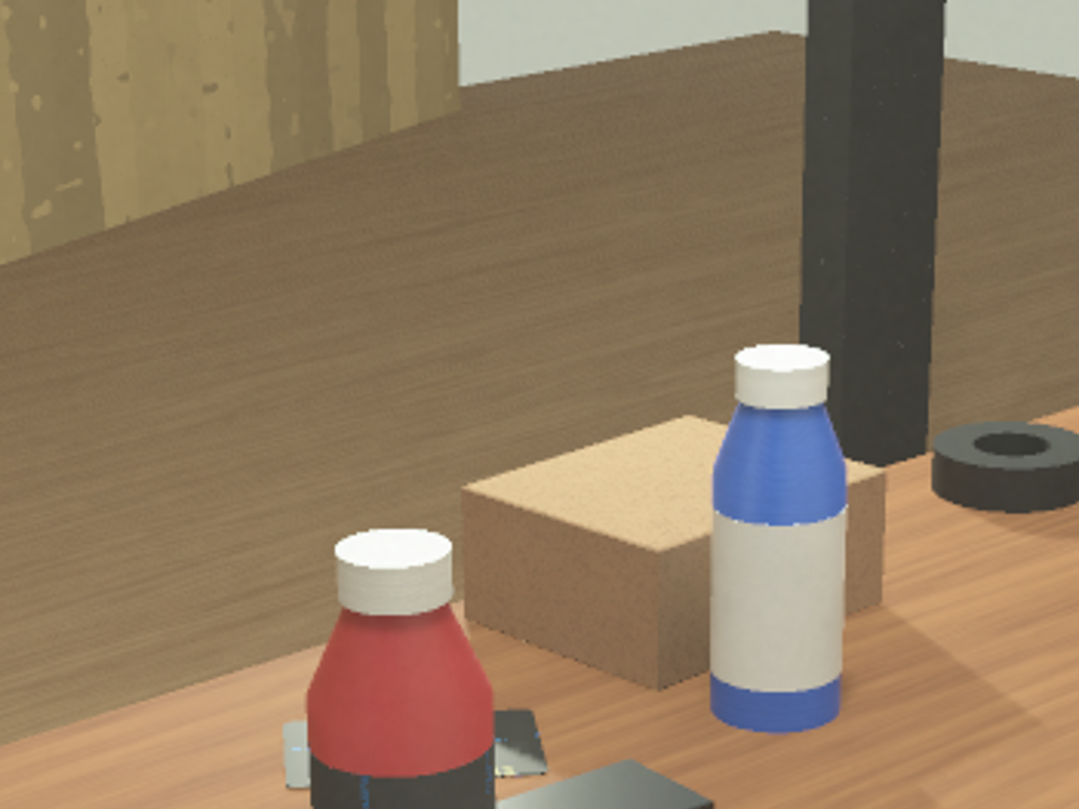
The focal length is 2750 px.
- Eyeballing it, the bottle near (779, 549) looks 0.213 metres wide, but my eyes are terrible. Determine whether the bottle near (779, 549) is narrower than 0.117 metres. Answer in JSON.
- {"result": true}
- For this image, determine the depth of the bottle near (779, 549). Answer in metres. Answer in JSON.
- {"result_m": 0.898}
